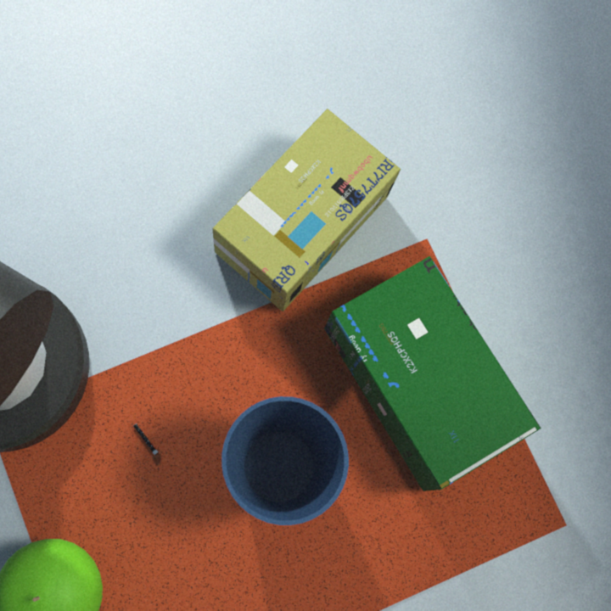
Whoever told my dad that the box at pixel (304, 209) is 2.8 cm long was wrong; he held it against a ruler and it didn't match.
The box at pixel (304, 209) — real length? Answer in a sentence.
It's about 14.6 cm long.
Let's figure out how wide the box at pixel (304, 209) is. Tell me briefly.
roughly 8.3 cm
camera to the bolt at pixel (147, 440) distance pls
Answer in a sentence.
The depth is 69.9 cm.
